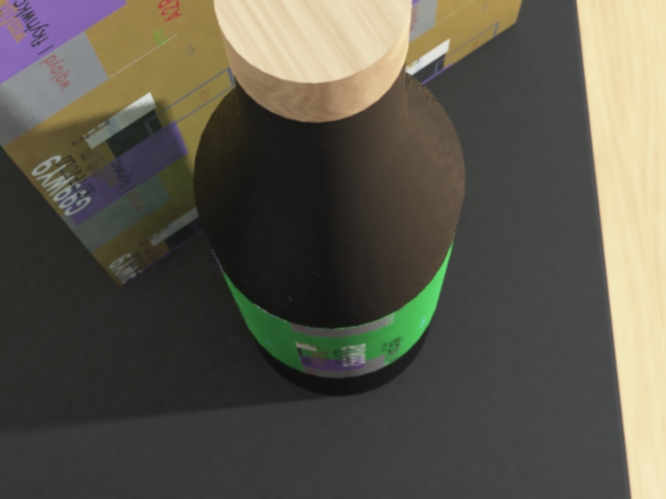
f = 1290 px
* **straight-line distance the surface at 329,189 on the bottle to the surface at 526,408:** 19cm.
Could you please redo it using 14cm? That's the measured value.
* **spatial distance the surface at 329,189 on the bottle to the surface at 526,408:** 14cm.
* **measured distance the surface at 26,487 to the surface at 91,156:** 10cm.
